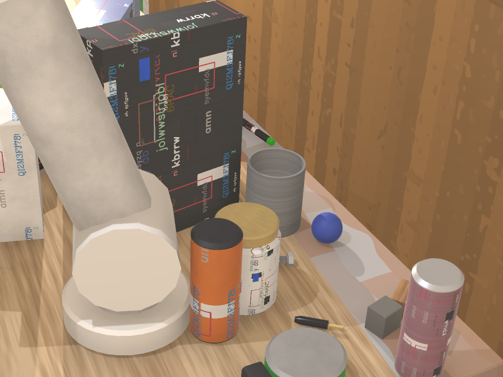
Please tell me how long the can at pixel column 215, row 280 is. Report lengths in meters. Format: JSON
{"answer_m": 0.138}
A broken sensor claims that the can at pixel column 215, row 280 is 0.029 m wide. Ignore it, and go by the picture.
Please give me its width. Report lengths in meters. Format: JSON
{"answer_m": 0.051}
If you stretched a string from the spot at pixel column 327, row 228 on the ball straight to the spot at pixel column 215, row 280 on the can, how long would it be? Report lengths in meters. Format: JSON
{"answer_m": 0.235}
